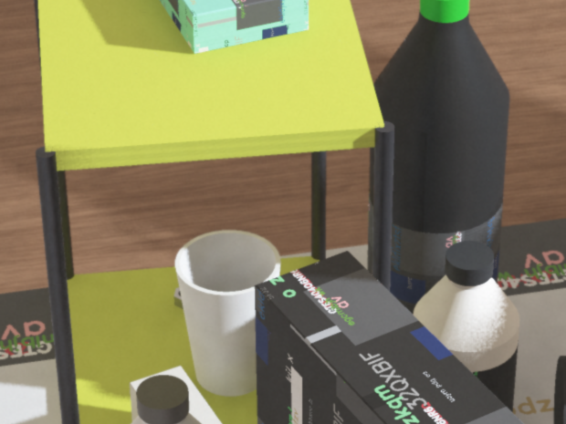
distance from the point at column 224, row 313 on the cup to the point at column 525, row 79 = 1946 mm
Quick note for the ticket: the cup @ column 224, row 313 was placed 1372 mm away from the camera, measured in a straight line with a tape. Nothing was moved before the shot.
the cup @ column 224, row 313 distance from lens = 1372 mm
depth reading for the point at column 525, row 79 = 3254 mm
